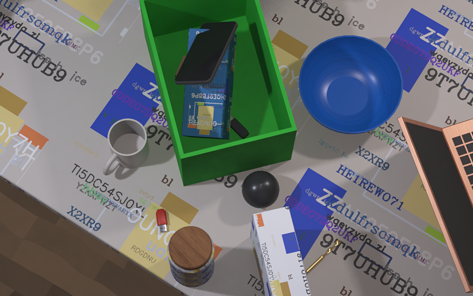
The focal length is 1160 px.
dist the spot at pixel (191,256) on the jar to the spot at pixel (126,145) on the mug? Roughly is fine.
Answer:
31 centimetres
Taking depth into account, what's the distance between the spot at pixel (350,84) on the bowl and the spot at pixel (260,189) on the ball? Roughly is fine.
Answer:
28 centimetres
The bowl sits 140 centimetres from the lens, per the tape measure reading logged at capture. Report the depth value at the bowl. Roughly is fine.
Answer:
140 centimetres
